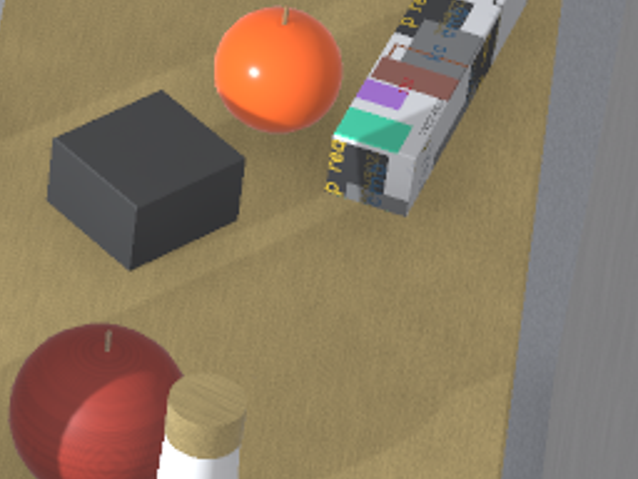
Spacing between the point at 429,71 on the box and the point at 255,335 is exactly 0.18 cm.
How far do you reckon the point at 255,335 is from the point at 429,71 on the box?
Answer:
It looks closer to 0.18 meters, so I'd double-check that 0.18 cm.
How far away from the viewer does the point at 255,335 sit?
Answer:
2.25 meters from the camera.
